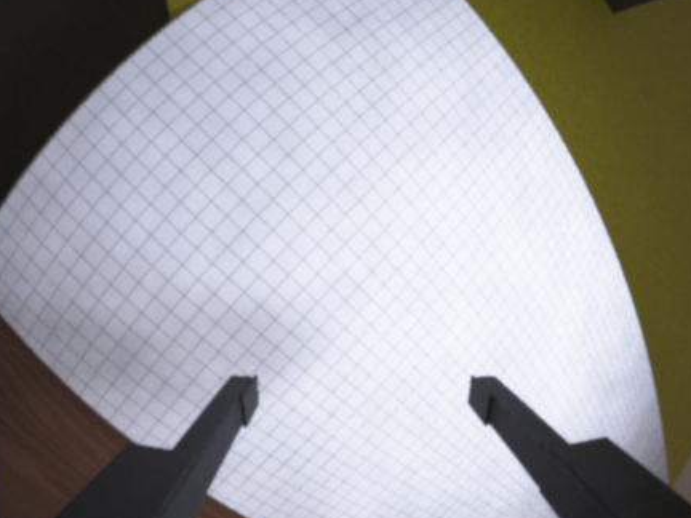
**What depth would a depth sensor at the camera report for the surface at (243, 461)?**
About 0.206 m.

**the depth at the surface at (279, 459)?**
About 0.214 m.

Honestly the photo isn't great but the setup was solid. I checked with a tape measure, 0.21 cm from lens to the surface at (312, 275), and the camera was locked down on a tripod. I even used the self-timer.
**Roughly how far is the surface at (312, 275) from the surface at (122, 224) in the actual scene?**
About 0.109 m.

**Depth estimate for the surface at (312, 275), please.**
About 0.209 m, going by the photo. Is 0.21 cm a typo?

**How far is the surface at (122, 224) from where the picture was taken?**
About 0.172 m.

